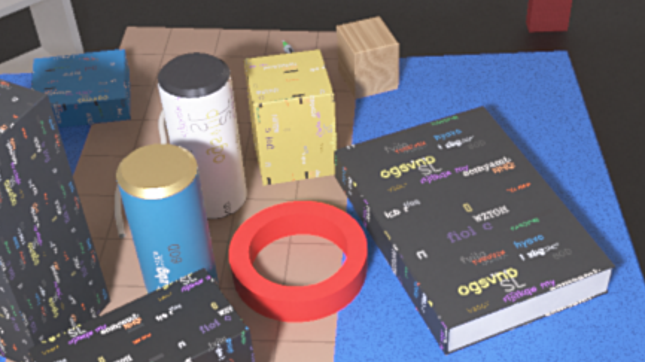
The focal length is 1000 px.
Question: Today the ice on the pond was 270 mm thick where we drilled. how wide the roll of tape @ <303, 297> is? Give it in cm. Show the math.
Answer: Depth: about 75.7 cm
Endpoints: (230, 262), (365, 262)
Size in the image = 365 - 230 = 135 px
True size = depth * size in the image / focal length = 75.7 * 135 / 1000 = 10.2 cm
